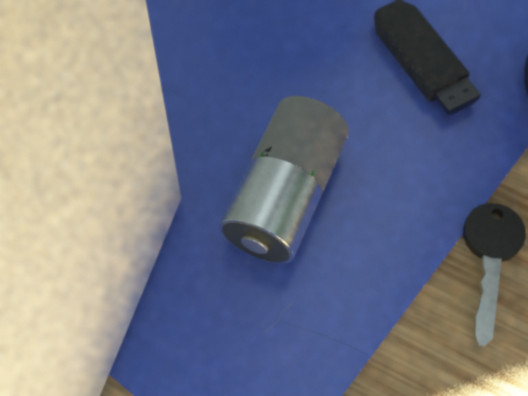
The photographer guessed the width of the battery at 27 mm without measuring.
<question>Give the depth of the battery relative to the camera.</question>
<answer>About 256 mm</answer>
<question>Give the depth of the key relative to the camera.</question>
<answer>About 270 mm</answer>
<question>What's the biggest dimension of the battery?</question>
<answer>About 55 mm</answer>
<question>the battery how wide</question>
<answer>About 25 mm</answer>
